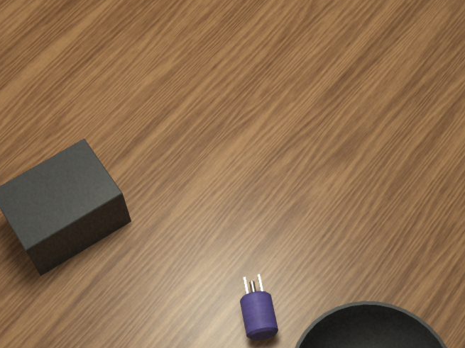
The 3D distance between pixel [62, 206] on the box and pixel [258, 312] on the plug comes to 19.2 centimetres.
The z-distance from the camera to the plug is 71.2 centimetres.
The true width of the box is 9.5 centimetres.
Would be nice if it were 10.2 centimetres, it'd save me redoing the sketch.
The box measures 9.5 centimetres across.
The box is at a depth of 73.7 centimetres.
